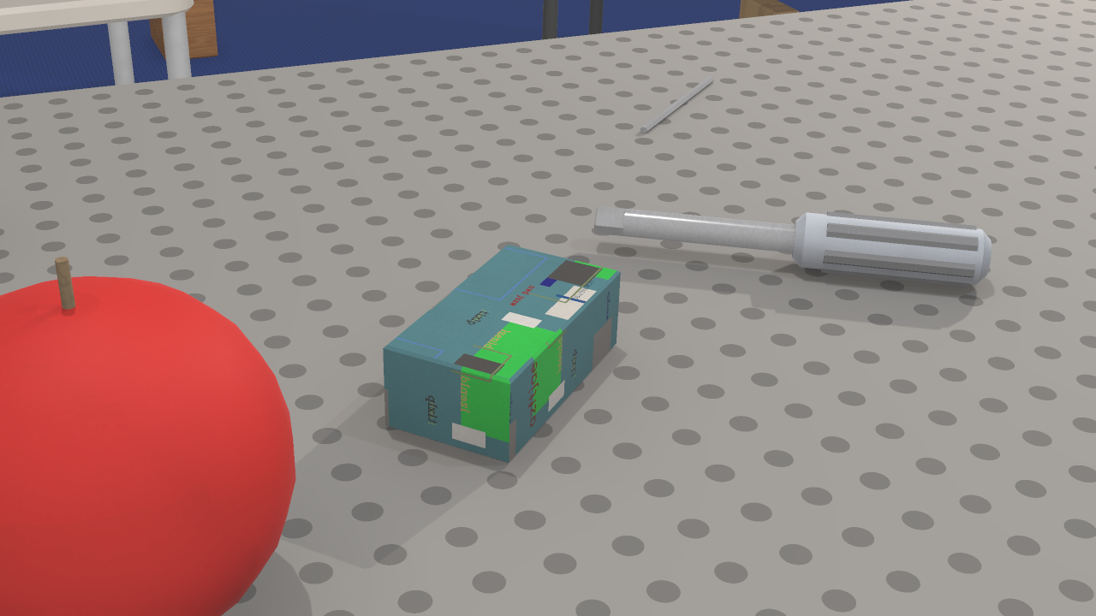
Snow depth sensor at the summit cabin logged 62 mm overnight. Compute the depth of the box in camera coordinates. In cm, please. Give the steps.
True size: about 4.4 cm
Opposite edges: (445, 297), (562, 402)
Size in the image = sqrt((562 - 445)^2 + (402 - 297)^2) = 157 px
Focal length: about 1370 px
Distance from the camera = focal length * true size / size in the image = 1370 * 4.4 / 157 = 38.4 cm
